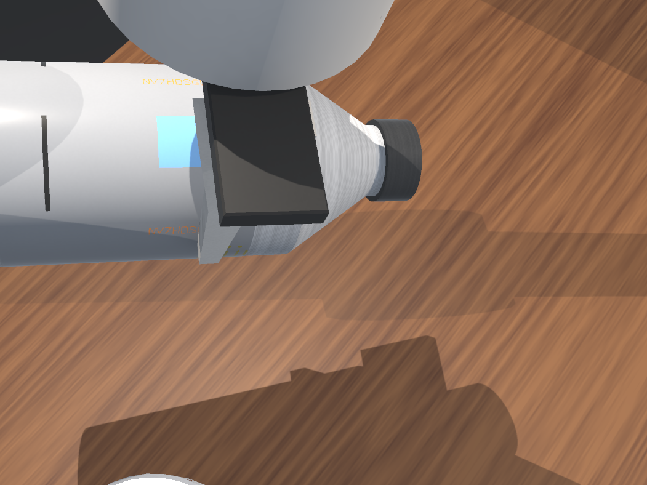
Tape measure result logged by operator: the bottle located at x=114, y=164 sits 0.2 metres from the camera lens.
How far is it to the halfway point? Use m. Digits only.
0.1

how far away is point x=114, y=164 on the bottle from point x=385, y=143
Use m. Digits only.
0.084

